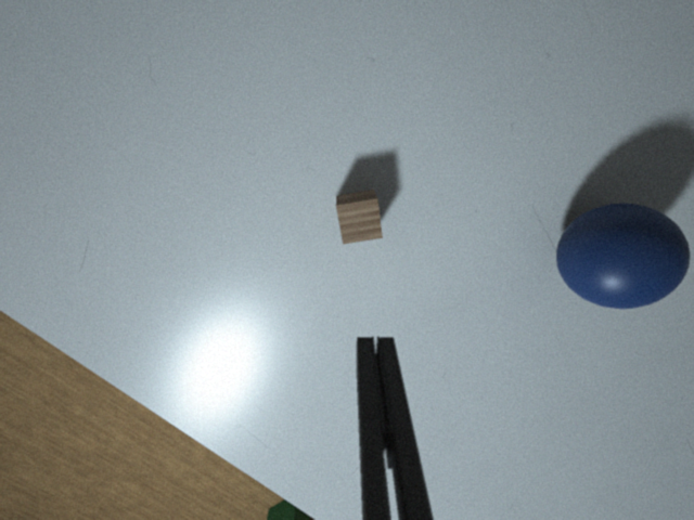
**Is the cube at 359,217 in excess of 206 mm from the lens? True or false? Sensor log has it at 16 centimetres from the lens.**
false

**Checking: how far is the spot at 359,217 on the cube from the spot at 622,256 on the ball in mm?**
It comes to 109 mm.

